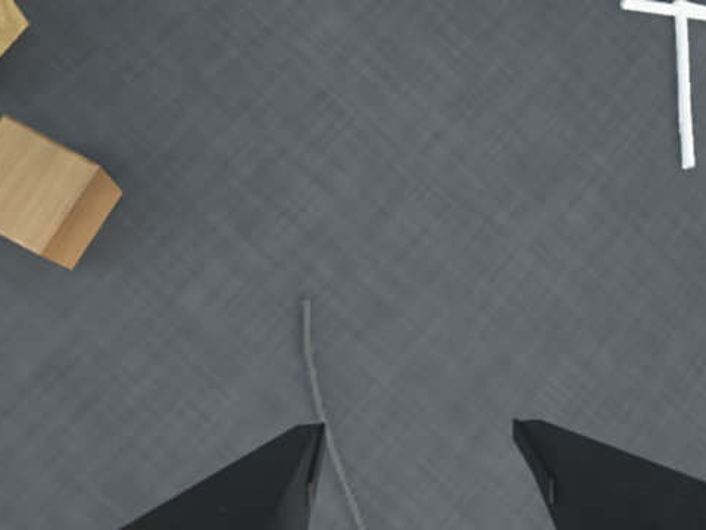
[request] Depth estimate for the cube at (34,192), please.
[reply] It's about 196 millimeters away.
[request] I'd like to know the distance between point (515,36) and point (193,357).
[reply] Close to 200 millimeters.
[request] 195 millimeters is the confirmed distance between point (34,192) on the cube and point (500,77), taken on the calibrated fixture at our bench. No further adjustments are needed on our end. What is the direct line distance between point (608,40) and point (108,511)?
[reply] 294 millimeters
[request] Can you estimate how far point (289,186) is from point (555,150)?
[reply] I get 121 millimeters.
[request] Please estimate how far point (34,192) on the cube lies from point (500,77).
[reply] The answer is 195 millimeters.
